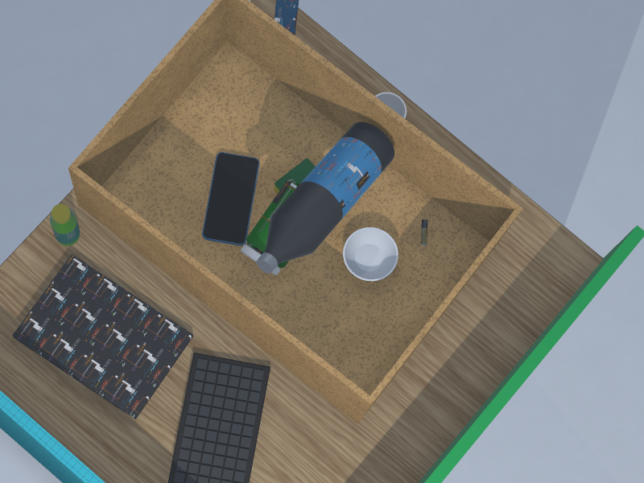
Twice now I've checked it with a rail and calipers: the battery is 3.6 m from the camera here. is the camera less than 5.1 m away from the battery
yep
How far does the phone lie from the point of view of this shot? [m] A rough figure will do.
about 3.6 m
